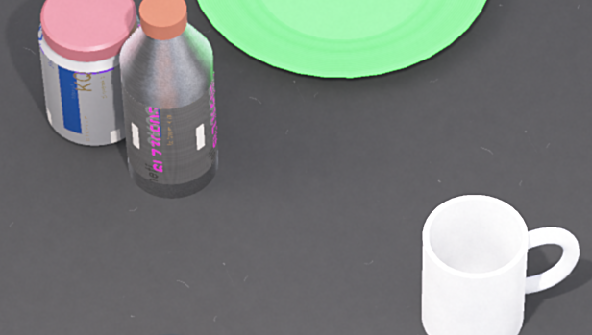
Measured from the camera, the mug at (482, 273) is 2.4 m away.
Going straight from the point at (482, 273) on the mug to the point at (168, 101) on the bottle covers 0.2 m.
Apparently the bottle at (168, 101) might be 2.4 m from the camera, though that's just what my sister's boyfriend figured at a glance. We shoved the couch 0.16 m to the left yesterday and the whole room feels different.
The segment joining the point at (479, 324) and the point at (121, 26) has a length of 0.3 m.
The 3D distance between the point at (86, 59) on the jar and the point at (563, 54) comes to 0.3 m.
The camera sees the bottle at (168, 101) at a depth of 2.3 m.
